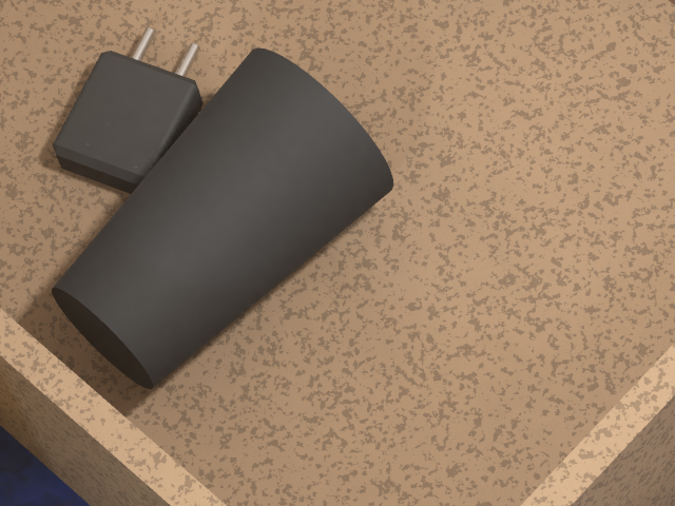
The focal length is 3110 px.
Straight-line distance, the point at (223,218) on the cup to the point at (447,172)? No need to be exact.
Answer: Around 11 cm.
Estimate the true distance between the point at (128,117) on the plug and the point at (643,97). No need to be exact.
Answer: They're about 19 cm apart.
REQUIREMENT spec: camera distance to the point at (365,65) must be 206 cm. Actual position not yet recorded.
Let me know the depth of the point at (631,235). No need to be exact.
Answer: That's 114 cm.
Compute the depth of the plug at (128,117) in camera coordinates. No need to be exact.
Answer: About 116 cm.
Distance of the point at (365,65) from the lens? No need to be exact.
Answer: The camera is 118 cm from the point at (365,65).
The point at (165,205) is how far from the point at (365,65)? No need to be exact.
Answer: It comes to 13 cm.
